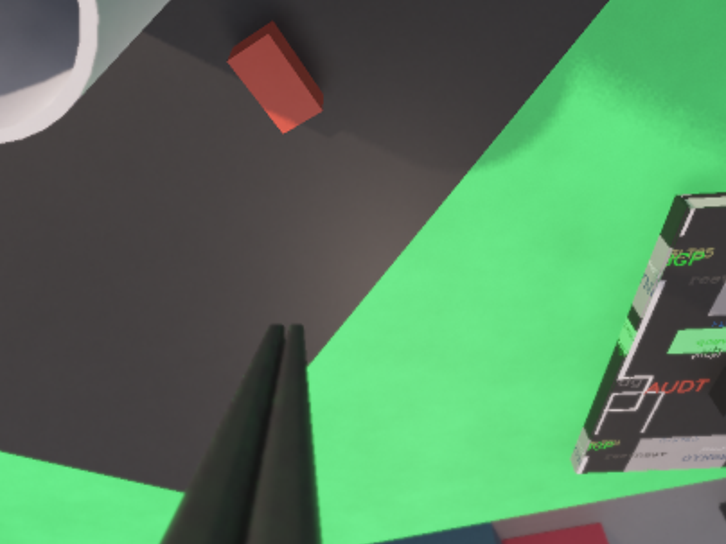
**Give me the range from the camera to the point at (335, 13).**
7.2 in

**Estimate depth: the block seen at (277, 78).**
7.2 in

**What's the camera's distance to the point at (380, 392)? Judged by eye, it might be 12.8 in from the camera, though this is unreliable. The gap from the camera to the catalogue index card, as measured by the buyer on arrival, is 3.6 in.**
13.4 in

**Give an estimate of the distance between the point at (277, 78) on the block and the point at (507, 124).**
3.8 in

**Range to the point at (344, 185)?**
9.2 in

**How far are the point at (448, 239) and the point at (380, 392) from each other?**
5.1 in

